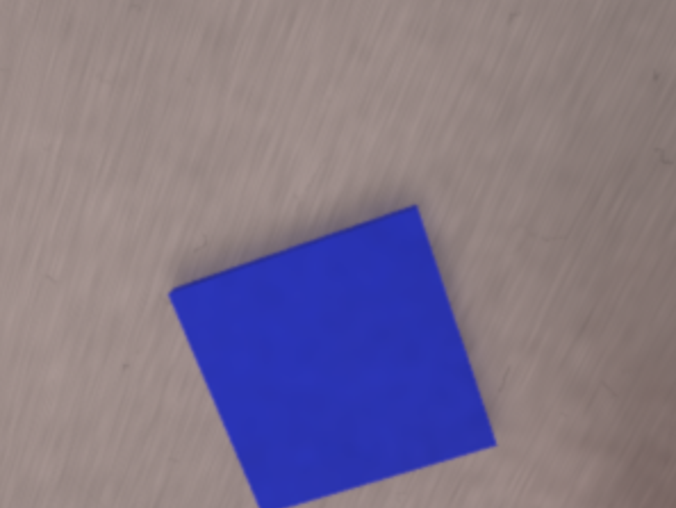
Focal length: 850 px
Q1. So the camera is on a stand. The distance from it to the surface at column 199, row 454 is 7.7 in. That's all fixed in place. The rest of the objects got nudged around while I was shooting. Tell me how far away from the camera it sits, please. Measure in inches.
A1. No need to estimate: it's 7.7 in.

